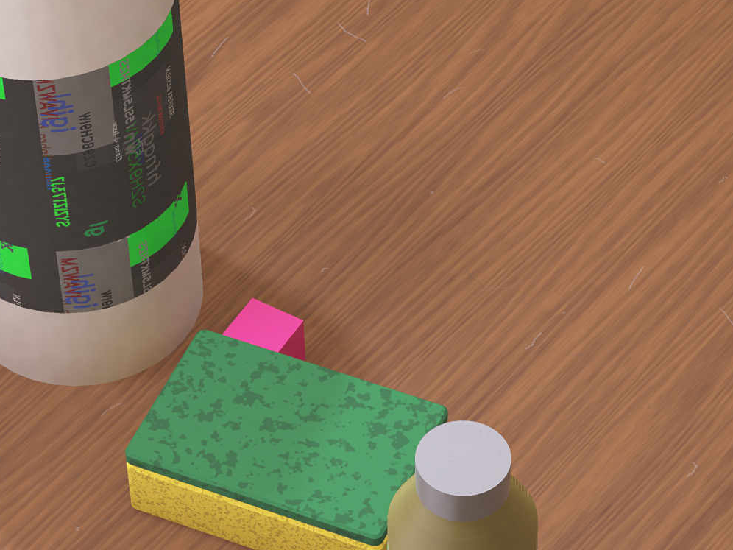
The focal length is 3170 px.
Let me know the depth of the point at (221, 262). The depth is 1.18 meters.
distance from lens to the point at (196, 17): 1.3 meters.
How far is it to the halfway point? That would be 0.65 meters.
